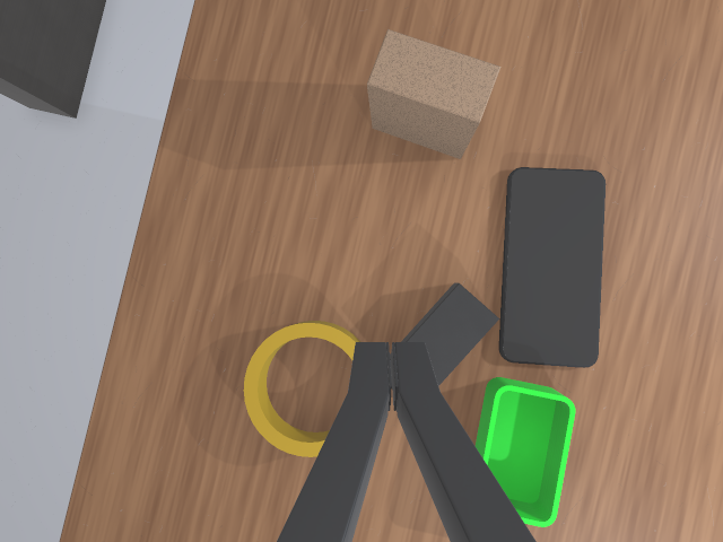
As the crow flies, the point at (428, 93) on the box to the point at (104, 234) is 1.297m.
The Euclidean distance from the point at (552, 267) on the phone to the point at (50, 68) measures 1.386m.
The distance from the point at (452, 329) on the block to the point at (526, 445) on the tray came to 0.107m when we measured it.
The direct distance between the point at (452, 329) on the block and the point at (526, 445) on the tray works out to 0.107m.
